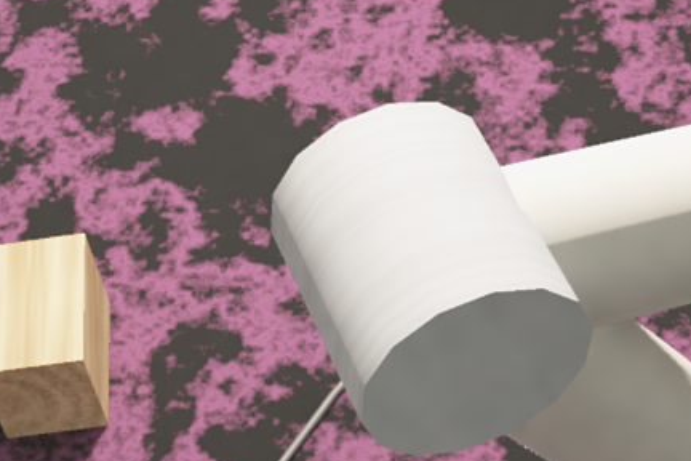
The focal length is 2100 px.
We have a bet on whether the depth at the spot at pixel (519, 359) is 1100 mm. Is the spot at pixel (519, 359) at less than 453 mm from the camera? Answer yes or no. No
